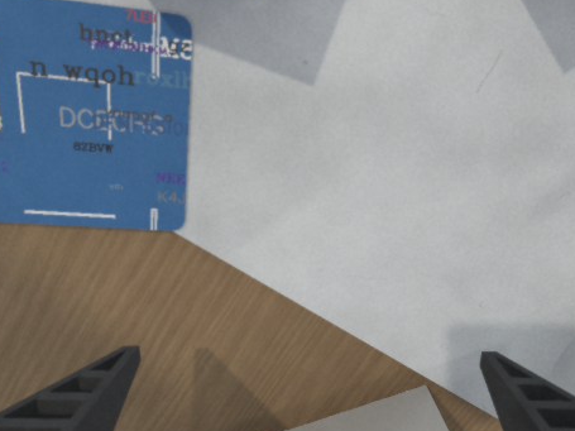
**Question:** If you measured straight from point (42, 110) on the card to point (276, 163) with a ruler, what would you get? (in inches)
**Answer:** 2.2

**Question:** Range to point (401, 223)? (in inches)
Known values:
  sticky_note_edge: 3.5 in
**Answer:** 5.5

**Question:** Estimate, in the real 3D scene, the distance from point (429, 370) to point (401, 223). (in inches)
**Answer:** 2.3

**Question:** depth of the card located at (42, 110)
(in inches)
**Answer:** 4.5

